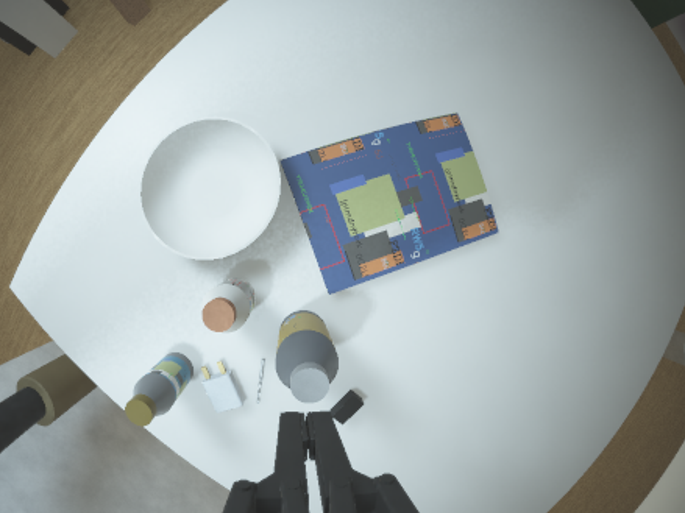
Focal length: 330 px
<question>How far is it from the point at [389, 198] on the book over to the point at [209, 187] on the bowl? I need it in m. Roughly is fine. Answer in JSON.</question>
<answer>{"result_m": 0.21}</answer>
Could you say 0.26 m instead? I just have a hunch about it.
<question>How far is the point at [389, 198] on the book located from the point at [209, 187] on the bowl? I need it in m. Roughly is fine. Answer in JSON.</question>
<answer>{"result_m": 0.21}</answer>
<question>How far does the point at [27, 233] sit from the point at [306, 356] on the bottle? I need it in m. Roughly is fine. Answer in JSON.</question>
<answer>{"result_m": 1.52}</answer>
